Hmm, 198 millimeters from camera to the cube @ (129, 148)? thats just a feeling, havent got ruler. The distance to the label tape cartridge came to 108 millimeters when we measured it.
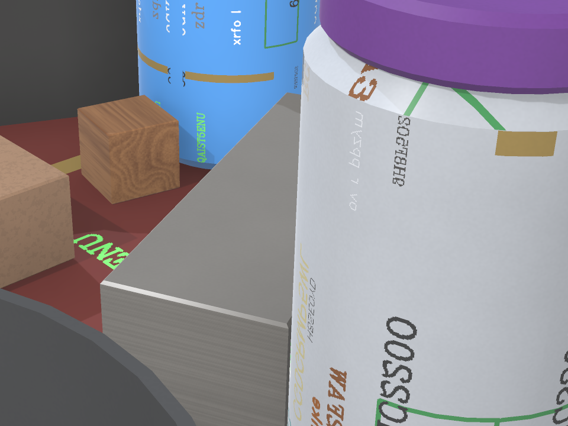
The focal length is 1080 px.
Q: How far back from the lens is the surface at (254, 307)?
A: 283 millimeters
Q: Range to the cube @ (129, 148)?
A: 438 millimeters
